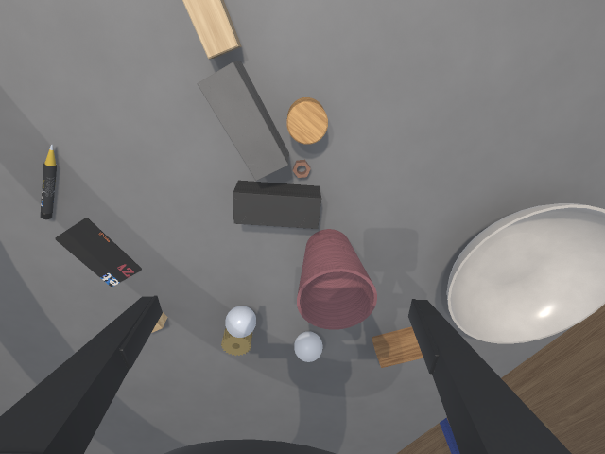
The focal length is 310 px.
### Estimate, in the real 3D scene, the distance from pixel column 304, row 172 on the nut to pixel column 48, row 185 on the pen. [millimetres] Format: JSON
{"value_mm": 264}

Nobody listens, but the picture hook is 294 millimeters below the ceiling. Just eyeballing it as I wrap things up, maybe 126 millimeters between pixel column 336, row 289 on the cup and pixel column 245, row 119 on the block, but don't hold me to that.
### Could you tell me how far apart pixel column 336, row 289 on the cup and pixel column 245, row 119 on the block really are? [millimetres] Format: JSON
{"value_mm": 205}

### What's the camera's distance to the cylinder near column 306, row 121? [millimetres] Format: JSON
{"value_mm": 272}

